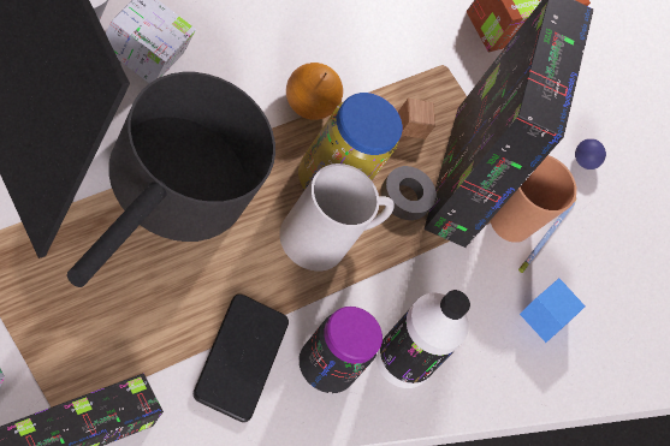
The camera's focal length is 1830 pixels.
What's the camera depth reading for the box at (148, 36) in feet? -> Its depth is about 6.9 ft.
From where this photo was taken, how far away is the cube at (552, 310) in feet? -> The cube at (552, 310) sits about 7.1 ft away.
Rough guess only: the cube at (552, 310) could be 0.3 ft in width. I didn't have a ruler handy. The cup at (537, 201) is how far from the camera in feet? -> Somewhere near 7.4 ft.
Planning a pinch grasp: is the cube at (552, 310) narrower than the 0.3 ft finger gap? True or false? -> true
